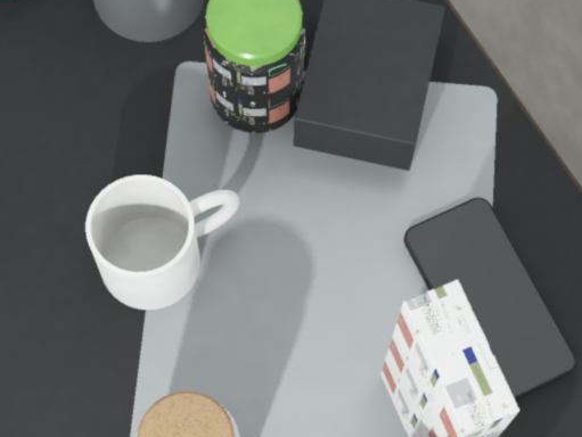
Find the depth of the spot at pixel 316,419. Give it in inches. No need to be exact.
39 inches.
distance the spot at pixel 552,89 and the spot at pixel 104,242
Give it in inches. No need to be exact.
33 inches.
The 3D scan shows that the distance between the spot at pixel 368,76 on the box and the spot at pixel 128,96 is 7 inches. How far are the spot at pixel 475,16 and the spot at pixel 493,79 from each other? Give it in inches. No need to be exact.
28 inches.
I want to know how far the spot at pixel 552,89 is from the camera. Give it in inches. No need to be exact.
64 inches.
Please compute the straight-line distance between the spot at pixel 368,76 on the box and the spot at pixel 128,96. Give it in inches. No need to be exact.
7 inches.
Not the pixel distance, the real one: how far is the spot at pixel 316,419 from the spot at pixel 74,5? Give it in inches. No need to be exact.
14 inches.
